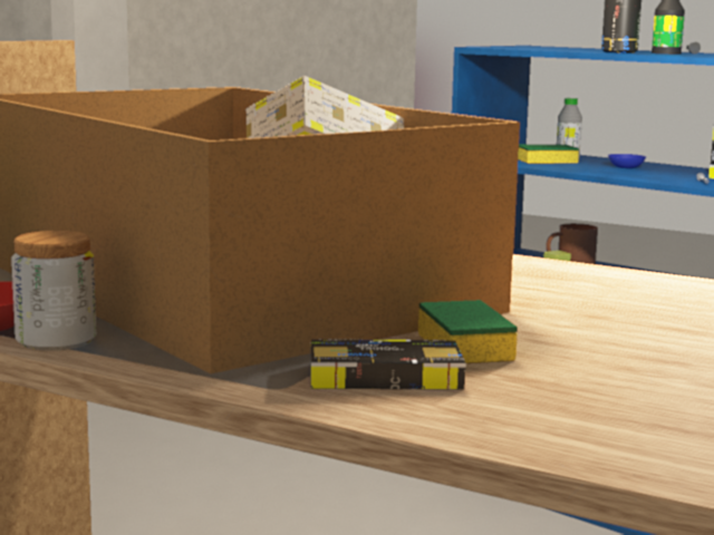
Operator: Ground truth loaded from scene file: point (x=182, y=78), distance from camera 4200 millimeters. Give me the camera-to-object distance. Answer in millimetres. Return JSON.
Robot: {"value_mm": 4200}
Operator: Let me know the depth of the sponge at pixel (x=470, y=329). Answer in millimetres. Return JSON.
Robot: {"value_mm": 896}
